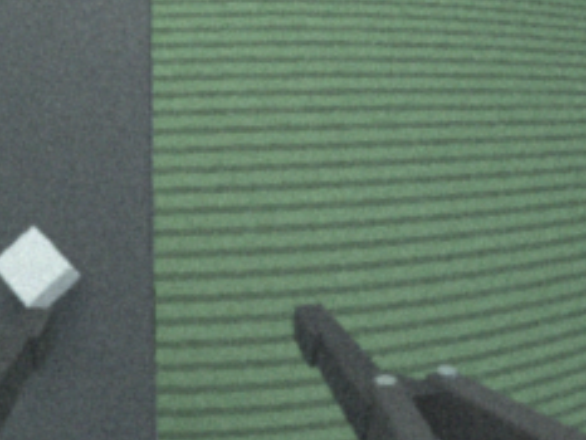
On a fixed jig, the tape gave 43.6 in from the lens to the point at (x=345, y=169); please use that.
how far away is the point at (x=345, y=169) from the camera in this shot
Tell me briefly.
No need to estimate: it's 43.6 in.

